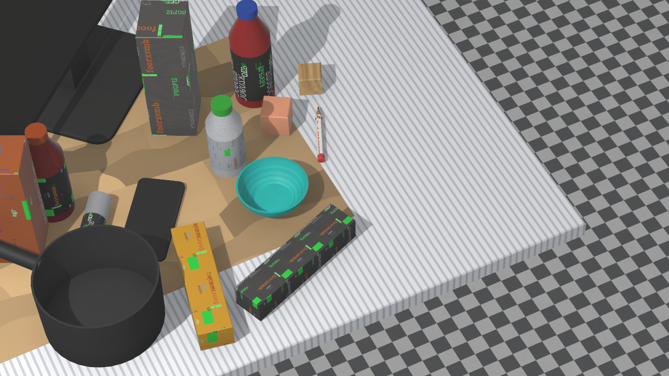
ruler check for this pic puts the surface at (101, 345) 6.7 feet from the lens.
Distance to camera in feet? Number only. 6.7
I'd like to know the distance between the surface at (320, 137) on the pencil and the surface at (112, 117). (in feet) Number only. 0.9
